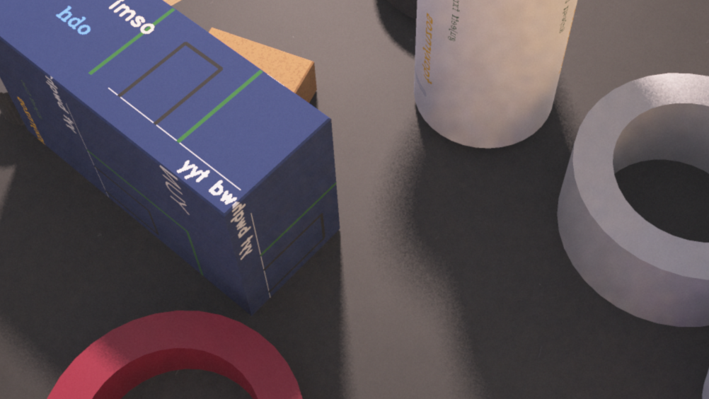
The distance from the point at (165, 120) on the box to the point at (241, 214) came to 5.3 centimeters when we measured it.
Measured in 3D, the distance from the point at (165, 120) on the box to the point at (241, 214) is 5.3 centimeters.
